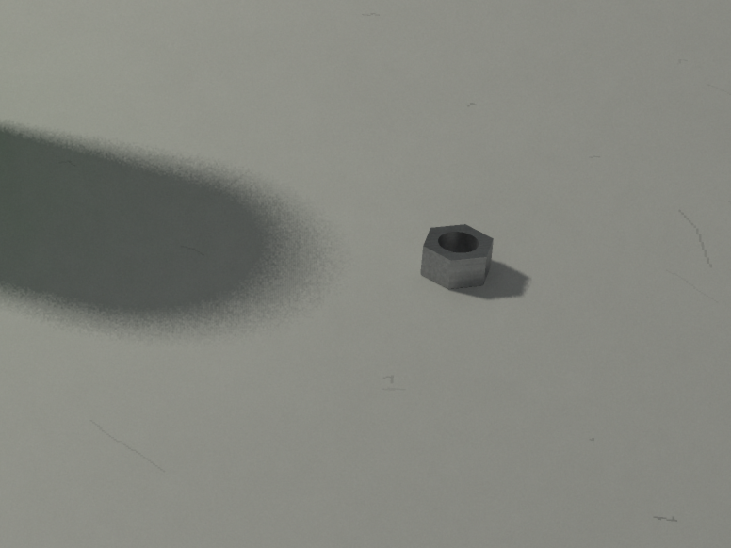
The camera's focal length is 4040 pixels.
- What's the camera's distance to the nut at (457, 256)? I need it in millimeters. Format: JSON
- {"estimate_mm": 1193}
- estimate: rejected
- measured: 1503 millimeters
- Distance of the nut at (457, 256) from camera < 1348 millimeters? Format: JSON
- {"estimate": false}
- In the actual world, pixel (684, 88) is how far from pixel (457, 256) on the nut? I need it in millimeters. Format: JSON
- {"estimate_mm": 195}
